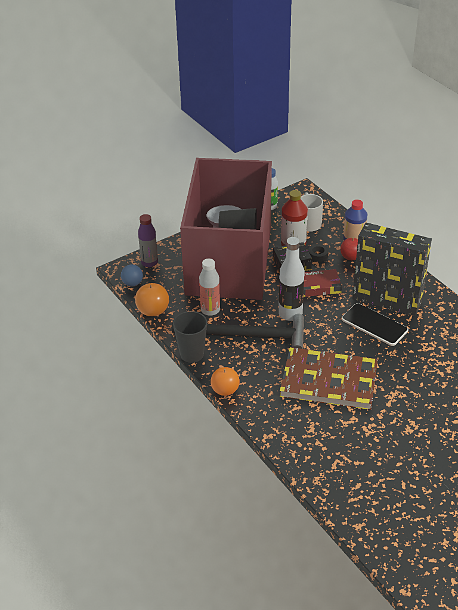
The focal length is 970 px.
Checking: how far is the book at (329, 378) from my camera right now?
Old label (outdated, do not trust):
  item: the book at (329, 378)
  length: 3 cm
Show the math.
Physical size: about 20.8 cm
Edges: (284, 371), (374, 384)
Size in the image = sqrt((374 - 284)^2 + (384 - 371)^2) = 91 px
Depth = focal length * physical size / size in the image = 970 * 20.8 / 91 = 221.7 cm
